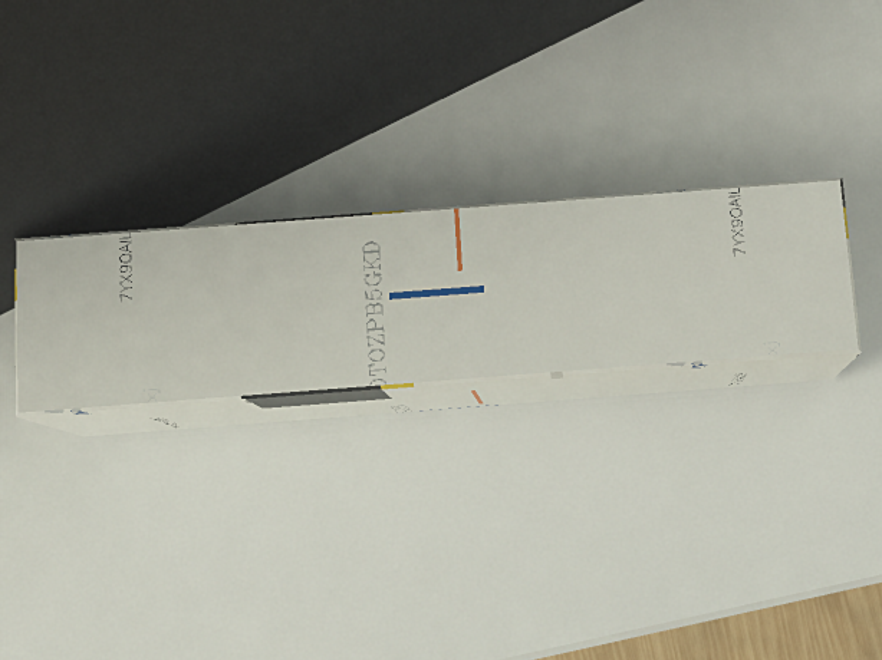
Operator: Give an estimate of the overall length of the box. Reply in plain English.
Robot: 19.5 centimeters end to end.
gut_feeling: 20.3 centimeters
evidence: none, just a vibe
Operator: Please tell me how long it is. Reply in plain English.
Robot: Roughly 19.5 centimeters at its longest.
